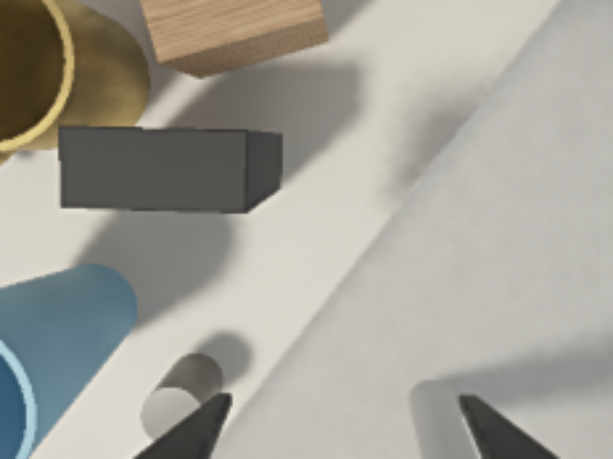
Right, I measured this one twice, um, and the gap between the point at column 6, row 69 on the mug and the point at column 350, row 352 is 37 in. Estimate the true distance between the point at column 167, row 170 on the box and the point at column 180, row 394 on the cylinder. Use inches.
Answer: approx. 4.7 in
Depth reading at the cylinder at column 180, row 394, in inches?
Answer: approx. 10.2 in
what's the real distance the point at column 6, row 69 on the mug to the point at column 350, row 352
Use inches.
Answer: 37 in
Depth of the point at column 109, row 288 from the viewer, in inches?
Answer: approx. 10.7 in
